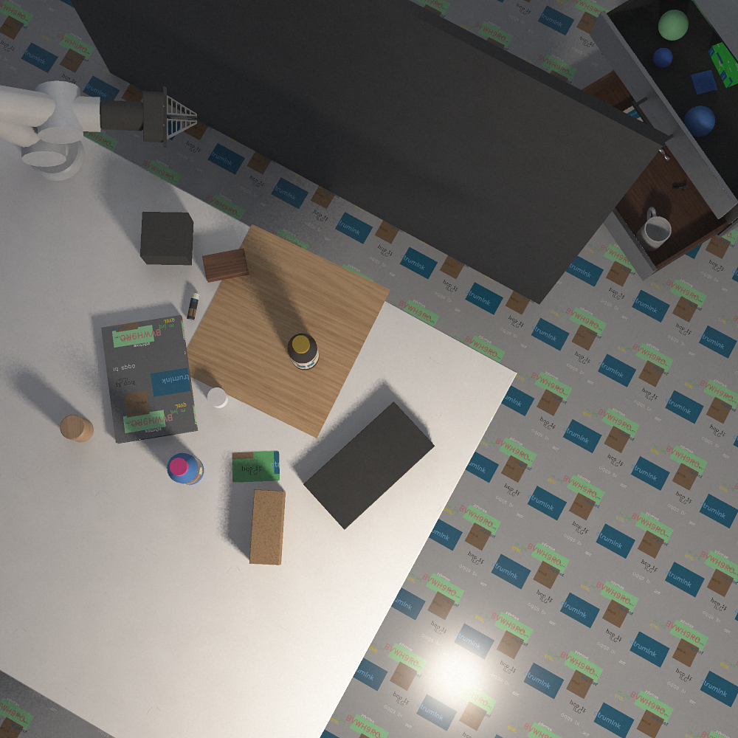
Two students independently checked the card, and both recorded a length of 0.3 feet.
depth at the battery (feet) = 6.8
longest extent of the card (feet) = 0.3
